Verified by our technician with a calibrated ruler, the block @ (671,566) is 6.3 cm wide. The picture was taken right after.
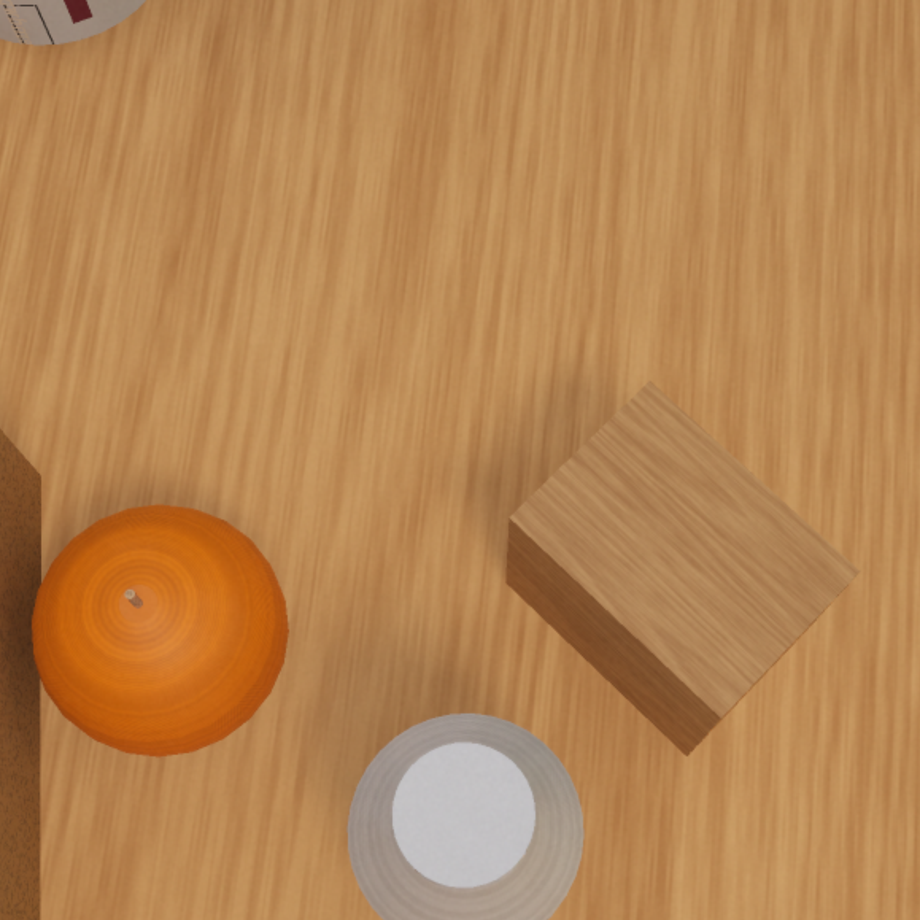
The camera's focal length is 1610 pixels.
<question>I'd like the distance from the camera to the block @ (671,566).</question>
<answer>35.1 cm from the camera.</answer>
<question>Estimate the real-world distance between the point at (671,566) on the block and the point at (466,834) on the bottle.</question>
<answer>Straight line: 8.9 cm.</answer>
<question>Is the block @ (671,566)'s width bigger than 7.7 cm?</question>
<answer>nope</answer>
